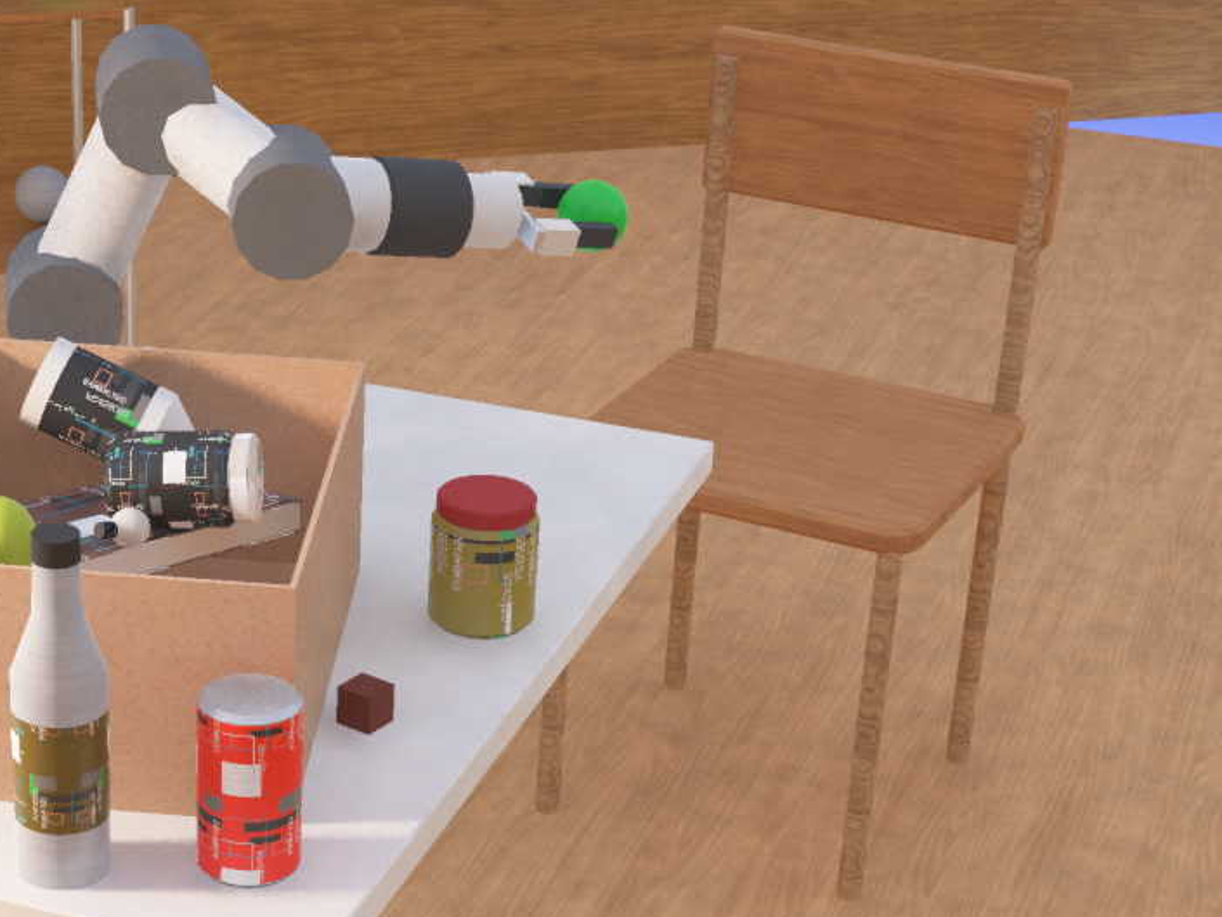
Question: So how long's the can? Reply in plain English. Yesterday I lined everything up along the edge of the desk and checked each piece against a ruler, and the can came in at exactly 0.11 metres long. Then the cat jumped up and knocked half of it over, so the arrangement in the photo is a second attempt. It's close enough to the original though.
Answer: Along its longest axis, the can measures 0.11 metres.

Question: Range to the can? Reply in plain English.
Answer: The camera is separated from the can by 1.49 metres.

